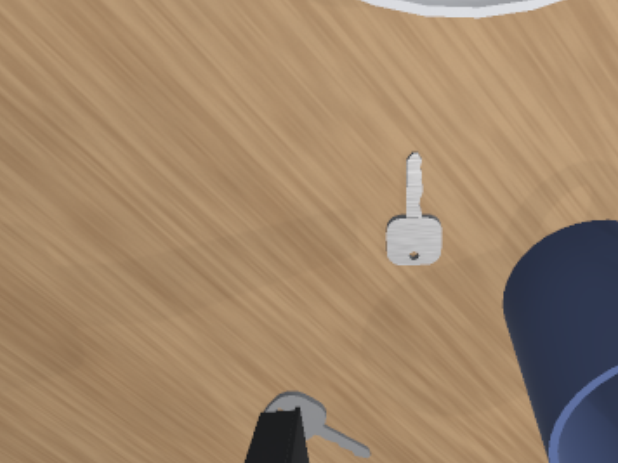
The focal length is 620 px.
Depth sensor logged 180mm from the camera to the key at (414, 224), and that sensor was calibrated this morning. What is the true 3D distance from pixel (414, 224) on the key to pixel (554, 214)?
42mm
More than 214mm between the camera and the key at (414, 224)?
no
